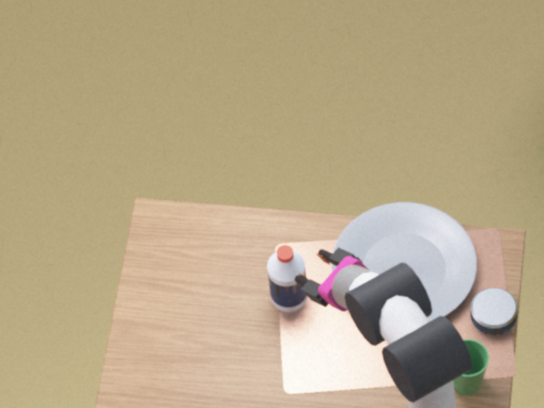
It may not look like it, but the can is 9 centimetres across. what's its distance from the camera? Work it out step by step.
Real span ~ 9.0 cm (from the question)
Opposite edges: (470, 311), (516, 311)
Apparent span = 516 - 470 = 46 px
Focal length ~ 2310 px
Distance from the camera = focal length * real span / apparent span = 2310 * 9.0 / 46 = 452.0 cm
